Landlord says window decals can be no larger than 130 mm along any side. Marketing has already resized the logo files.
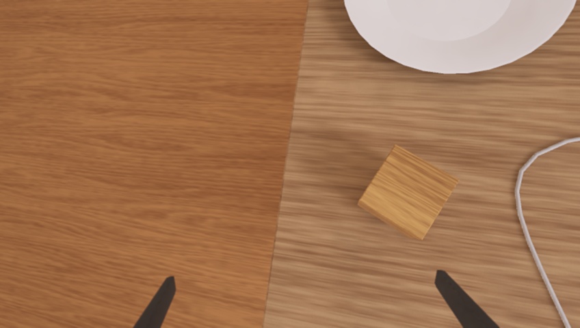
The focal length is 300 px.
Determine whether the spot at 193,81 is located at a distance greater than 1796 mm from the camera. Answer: No
